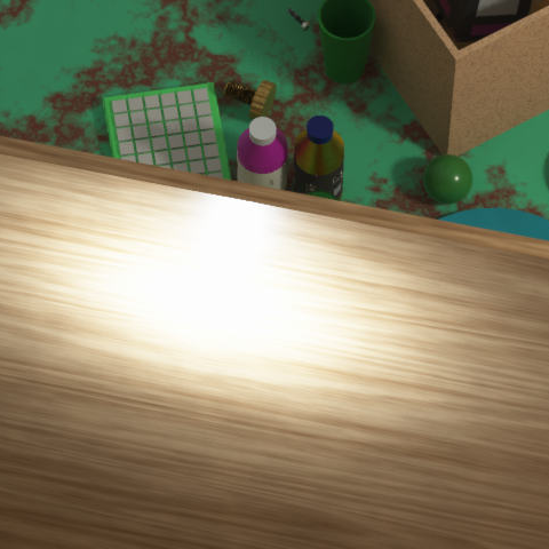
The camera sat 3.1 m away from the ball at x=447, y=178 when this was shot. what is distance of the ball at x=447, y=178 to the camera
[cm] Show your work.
Depth = 310.0 cm (as stated)
No estimate is needed, so the answer is 310.0 cm.
